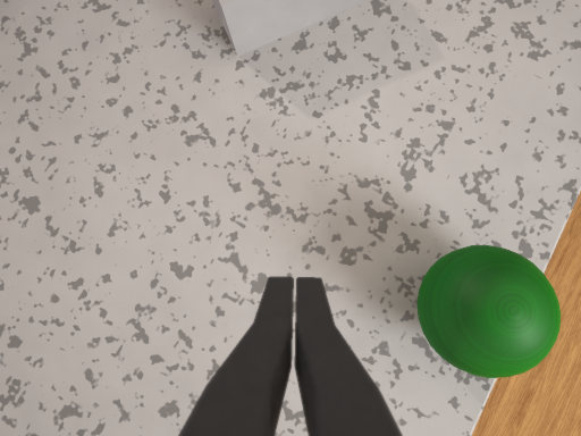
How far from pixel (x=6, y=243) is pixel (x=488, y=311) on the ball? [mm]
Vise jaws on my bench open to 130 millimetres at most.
292 millimetres.
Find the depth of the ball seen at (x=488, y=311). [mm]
180 millimetres.
